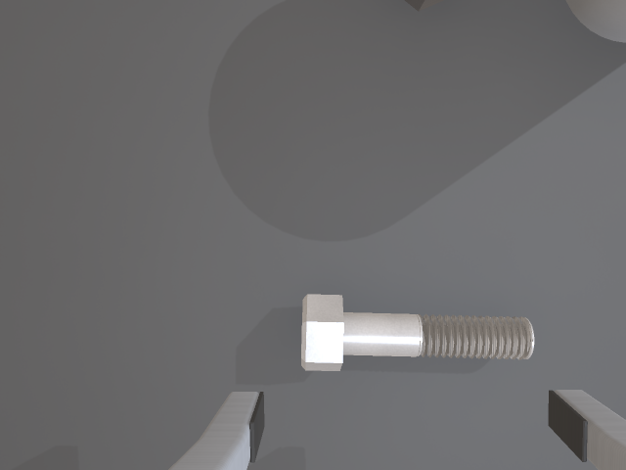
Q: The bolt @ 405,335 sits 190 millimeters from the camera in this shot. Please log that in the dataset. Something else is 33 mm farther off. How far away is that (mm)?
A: 223 mm.
